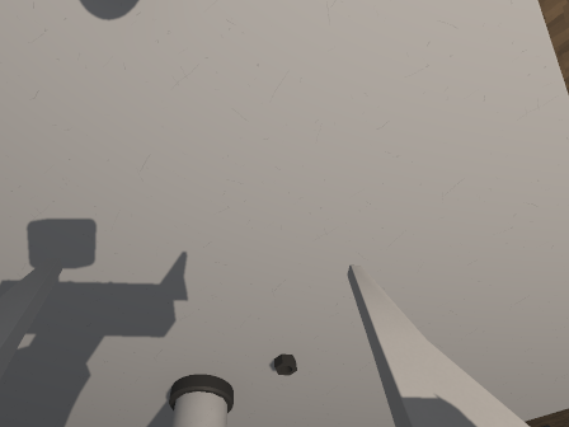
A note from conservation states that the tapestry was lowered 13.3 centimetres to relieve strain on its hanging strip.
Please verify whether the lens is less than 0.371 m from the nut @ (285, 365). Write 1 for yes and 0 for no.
0
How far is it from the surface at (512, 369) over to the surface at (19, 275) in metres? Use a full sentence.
The straight-line distance between the surface at (512, 369) and the surface at (19, 275) is 0.626 m.
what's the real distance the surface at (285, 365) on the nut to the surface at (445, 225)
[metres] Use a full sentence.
The straight-line distance between the surface at (285, 365) on the nut and the surface at (445, 225) is 0.254 m.
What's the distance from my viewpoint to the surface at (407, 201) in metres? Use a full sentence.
The camera is separated from the surface at (407, 201) by 0.349 m.
